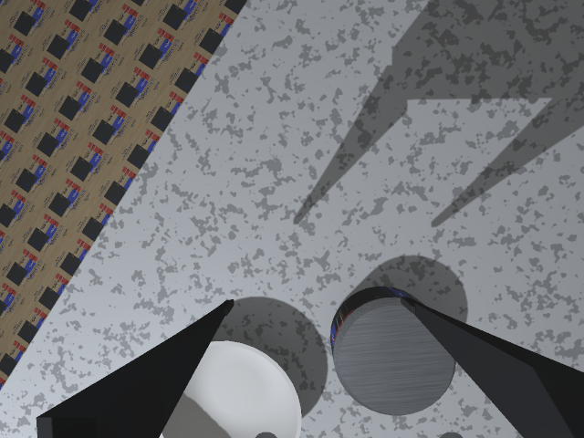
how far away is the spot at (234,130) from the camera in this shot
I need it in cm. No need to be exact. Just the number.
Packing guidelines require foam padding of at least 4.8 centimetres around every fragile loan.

21

